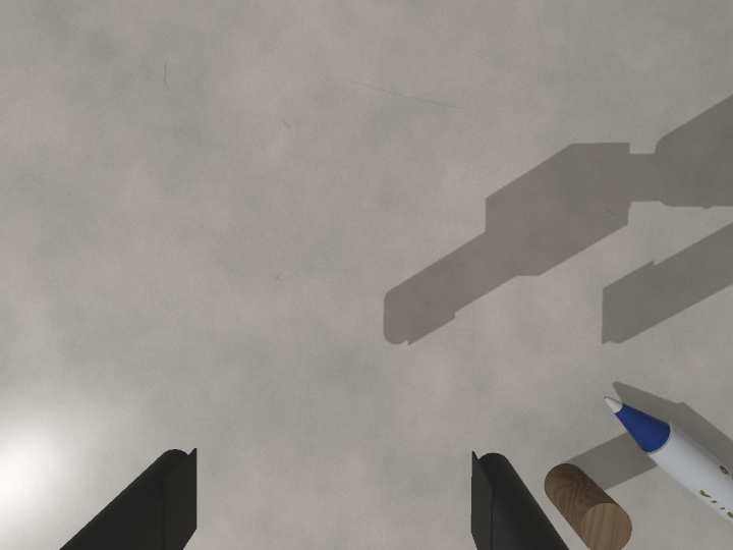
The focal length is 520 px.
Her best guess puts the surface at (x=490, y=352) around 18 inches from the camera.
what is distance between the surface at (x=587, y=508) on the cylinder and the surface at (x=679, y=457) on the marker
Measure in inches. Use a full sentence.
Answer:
The segment joining the surface at (x=587, y=508) on the cylinder and the surface at (x=679, y=457) on the marker has a length of 2 inches.
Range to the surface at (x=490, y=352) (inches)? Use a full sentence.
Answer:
The camera is separated from the surface at (x=490, y=352) by 8.9 inches.
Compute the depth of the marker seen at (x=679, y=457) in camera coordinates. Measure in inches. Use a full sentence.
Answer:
The marker seen at (x=679, y=457) is at a depth of 8.3 inches.
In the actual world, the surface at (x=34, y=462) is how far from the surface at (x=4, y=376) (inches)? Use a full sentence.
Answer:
Going straight from the surface at (x=34, y=462) to the surface at (x=4, y=376) covers 1.5 inches.
